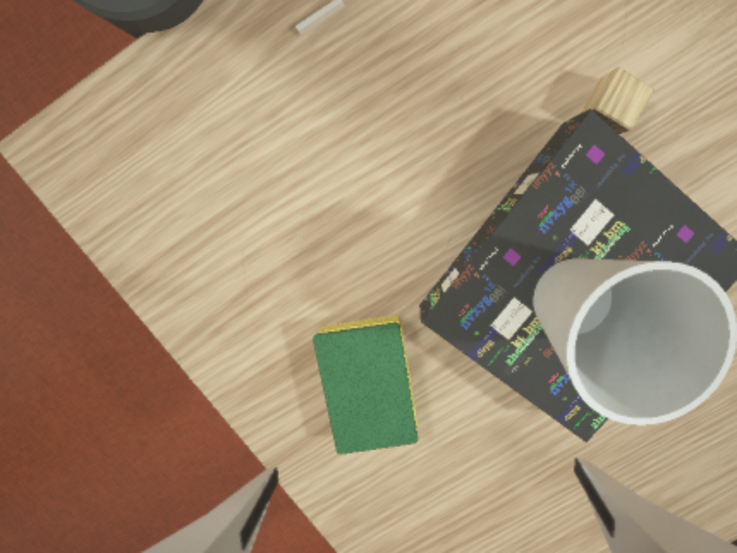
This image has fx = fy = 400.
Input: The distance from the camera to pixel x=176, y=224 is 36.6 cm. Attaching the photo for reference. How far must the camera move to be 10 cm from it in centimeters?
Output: 26.6
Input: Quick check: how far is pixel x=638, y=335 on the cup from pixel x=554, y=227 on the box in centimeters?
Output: 9.3
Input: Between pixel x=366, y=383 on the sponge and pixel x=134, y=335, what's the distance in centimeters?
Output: 128.3
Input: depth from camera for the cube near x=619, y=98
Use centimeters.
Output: 27.5
